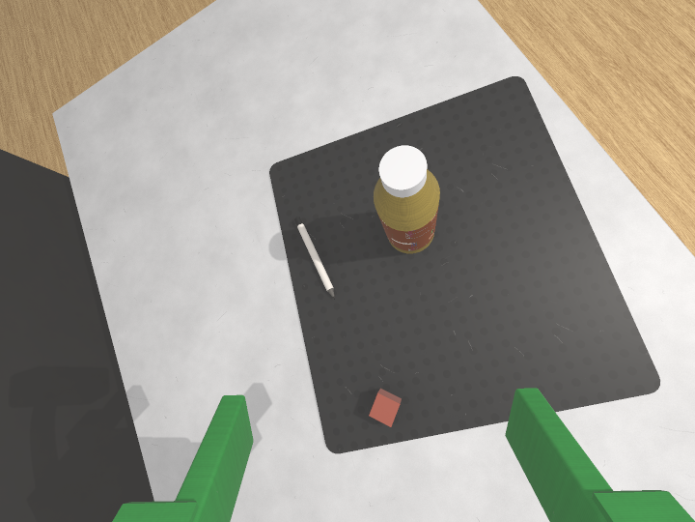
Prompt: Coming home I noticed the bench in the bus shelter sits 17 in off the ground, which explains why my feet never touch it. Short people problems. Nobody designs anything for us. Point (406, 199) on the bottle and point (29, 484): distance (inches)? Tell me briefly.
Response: Roughly 20.3 in in a straight line.

